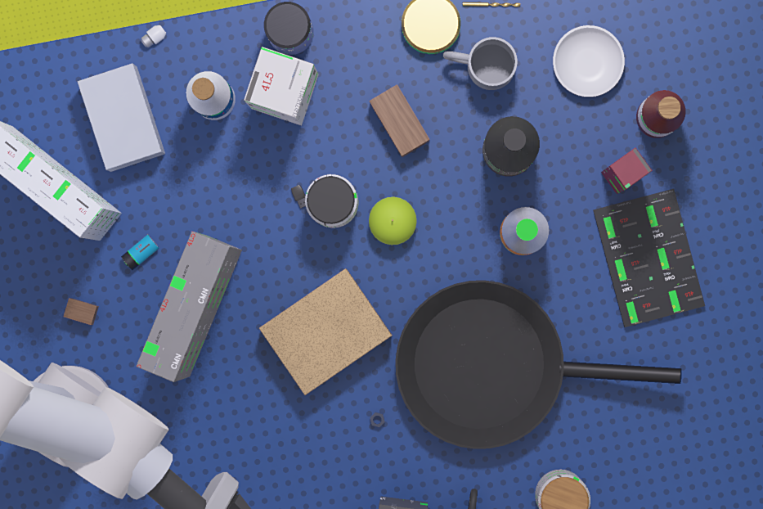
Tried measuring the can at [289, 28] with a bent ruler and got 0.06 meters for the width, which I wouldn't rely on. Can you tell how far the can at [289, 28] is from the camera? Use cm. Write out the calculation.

Actual span ≈ 6.4 cm
Endpoints: (268, 38), (309, 17)
Span in pixels = √((309 - 268)² + (38 - 17)²) = 46 px
Focal length ≈ 3080 px
Distance = focal length · actual span / span in pixels = 3080 · 6.4 / 46 = 428.5 cm
